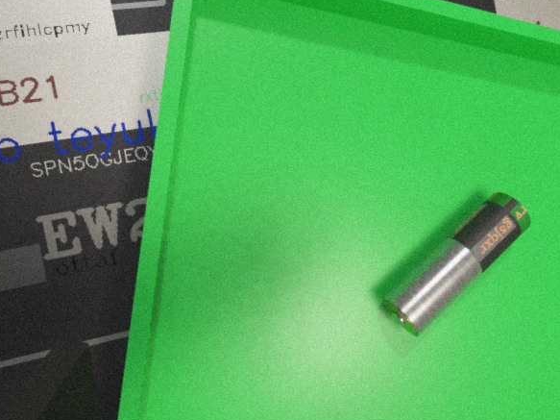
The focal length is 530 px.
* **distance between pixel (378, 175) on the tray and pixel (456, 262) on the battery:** 49 millimetres.
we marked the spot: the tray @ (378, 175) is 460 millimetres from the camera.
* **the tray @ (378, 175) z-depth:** 460 millimetres.
